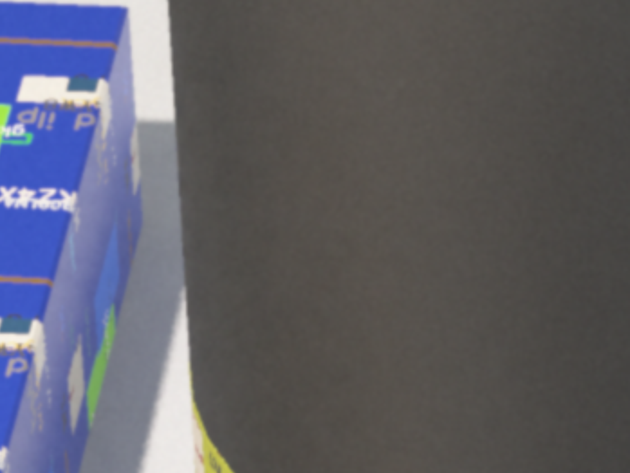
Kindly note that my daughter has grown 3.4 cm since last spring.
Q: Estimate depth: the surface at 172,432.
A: approx. 92.6 cm
